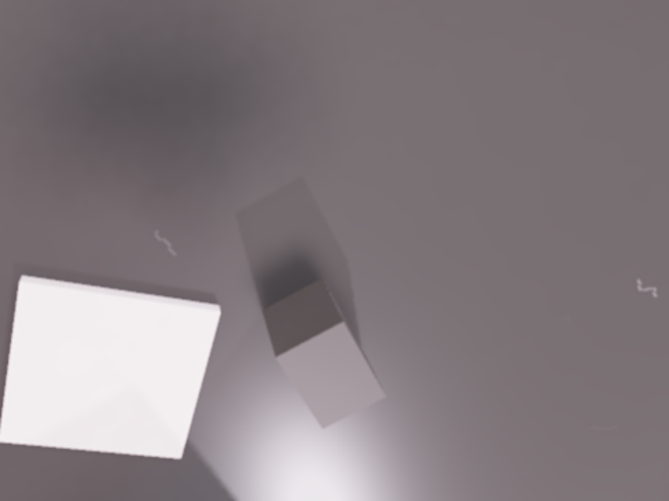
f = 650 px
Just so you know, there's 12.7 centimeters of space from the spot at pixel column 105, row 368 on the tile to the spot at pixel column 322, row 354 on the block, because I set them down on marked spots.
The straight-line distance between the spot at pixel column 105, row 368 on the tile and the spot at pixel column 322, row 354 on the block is 12.7 centimeters.
